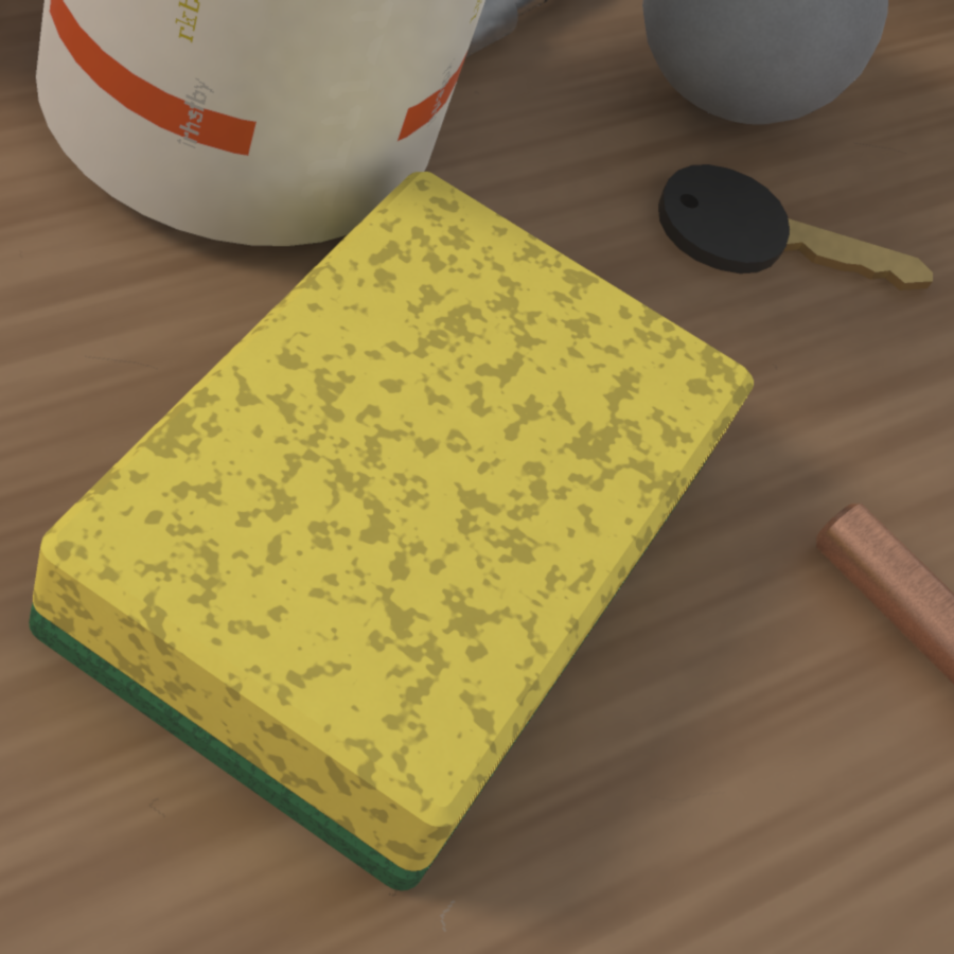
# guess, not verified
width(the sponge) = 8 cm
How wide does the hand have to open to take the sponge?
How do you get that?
Depth ≈ 27.4 cm
Opposite edges: (202, 378), (584, 639)
Size in the image = sqrt((584 - 202)^2 + (639 - 378)^2) = 463 px
Focal length ≈ 1800 px
Physical size = depth * size in the image / focal length = 27.4 * 463 / 1800 = 7.0 cm
